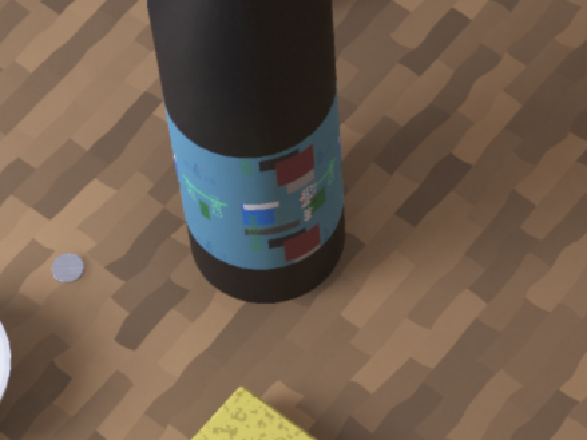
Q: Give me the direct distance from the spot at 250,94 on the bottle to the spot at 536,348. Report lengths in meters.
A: 0.258 m
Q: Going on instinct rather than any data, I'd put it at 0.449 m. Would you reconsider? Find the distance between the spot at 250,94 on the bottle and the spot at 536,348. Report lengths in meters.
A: 0.258 m
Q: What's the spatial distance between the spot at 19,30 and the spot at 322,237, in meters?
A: 0.255 m
